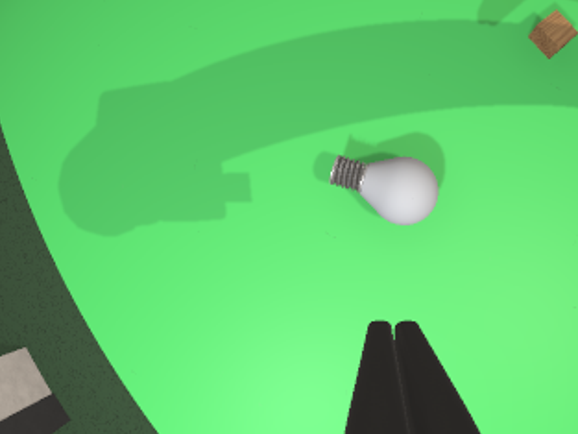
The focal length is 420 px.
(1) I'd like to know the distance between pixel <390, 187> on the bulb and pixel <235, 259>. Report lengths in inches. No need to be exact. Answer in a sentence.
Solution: The distance is about 6 inches.
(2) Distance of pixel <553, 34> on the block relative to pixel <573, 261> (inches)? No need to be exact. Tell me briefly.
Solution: ~8 inches
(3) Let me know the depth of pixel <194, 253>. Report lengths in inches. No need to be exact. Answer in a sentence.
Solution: It's 15 inches away.
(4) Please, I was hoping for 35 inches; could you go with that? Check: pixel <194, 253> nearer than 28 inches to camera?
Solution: Yes
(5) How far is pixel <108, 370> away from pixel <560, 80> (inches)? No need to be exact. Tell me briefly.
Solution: Around 66 inches.
